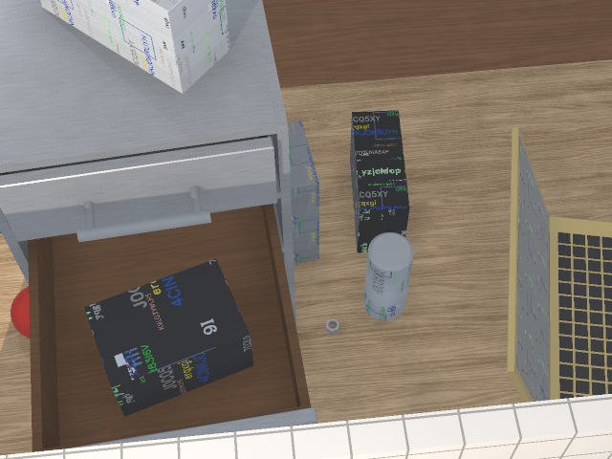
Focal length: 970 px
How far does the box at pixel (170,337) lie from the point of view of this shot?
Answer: 813 millimetres
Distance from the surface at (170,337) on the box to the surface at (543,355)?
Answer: 511 millimetres
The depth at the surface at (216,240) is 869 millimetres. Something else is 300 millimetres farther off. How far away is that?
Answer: 1169 millimetres
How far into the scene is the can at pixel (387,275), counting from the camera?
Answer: 1033 millimetres
